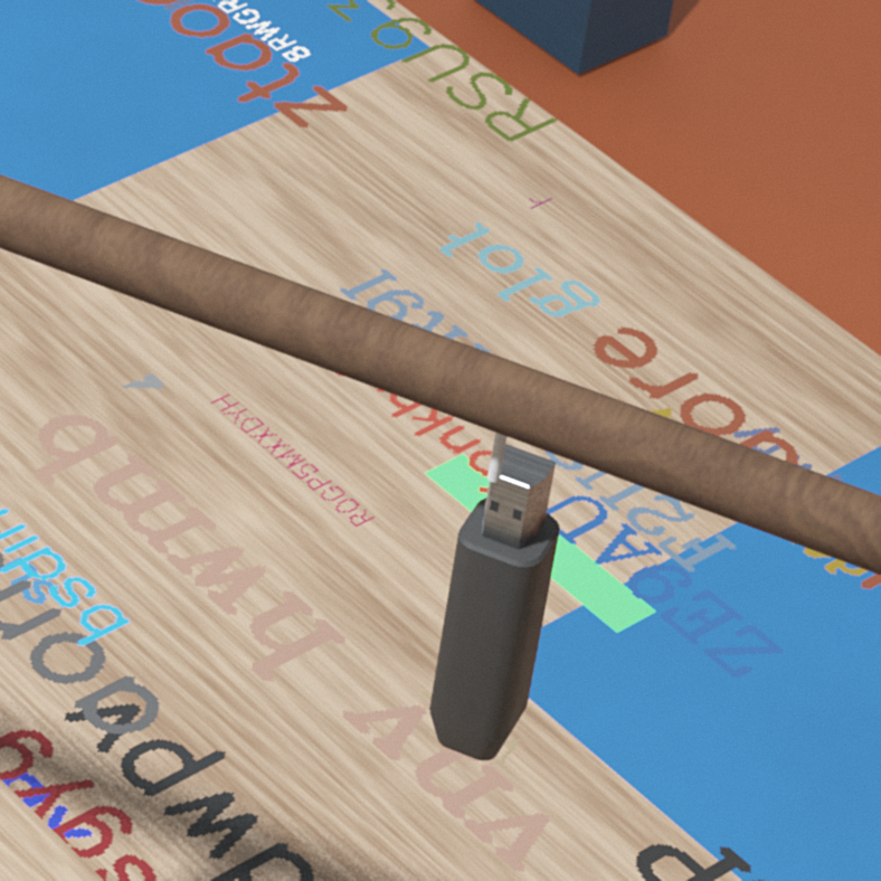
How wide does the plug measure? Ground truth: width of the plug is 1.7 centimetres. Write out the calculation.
Actual size ~ 1.7 cm (as stated)
No estimate is needed, so the answer is 1.7 cm.
